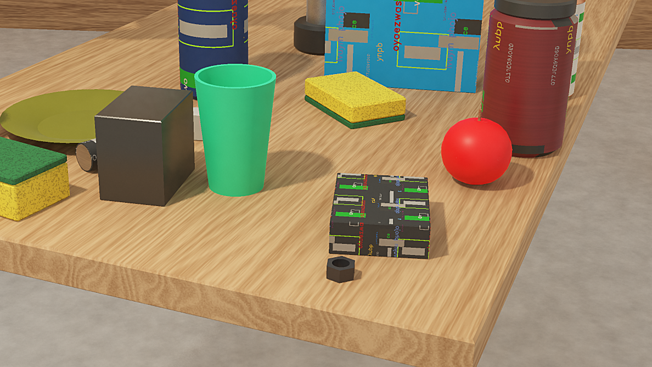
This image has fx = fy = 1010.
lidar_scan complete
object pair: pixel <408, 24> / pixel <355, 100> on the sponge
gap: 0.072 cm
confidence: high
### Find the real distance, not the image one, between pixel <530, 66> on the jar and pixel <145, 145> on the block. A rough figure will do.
Around 34 cm.

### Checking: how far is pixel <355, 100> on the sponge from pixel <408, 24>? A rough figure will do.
0.072 cm can't be right. It looks like about 14 cm.

